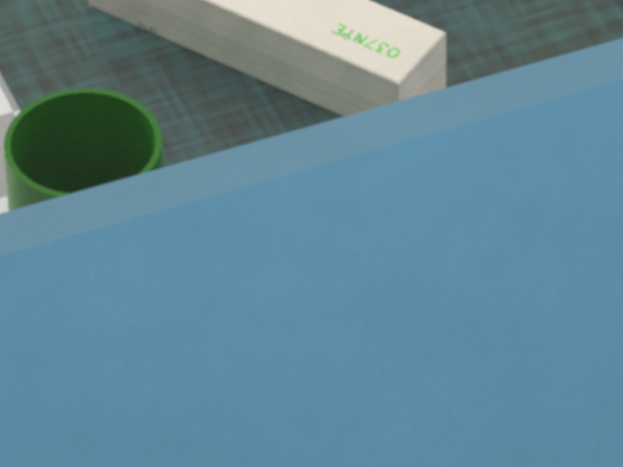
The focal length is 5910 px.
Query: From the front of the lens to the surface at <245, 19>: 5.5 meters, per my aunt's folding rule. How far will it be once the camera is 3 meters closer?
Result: 2.5 meters
